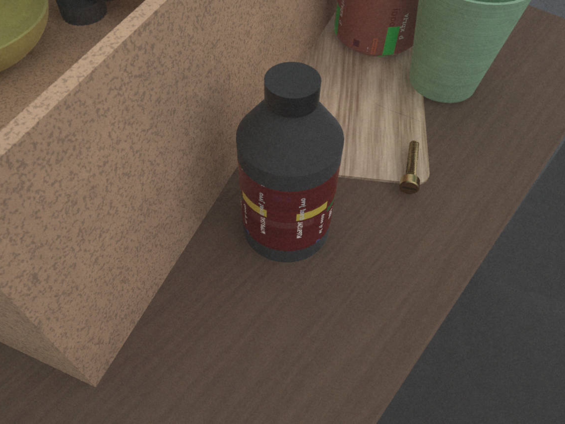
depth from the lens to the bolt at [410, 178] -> 14.3 in
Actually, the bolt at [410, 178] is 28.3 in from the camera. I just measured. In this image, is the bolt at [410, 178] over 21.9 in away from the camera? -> yep
